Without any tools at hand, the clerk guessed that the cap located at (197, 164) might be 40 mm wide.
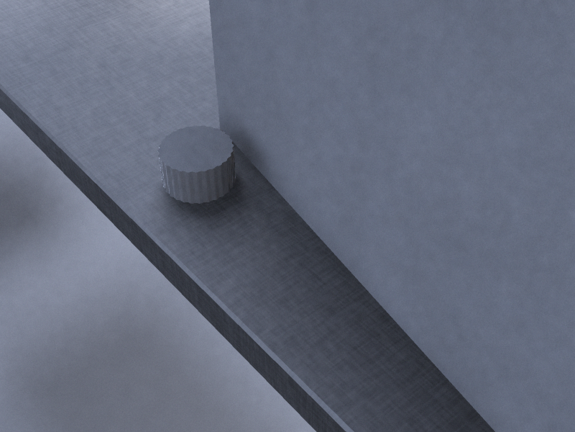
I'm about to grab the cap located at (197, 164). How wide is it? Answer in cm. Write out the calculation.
Depth ≈ 50.5 cm
Endpoints: (161, 170), (233, 158)
Size in the image = √((233 − 161)² + (170 − 158)²) = 73 px
Focal length ≈ 820 px
Physical size = depth × size in the image ÷ focal length = 50.5 × 73 ÷ 820 = 4.5 cm
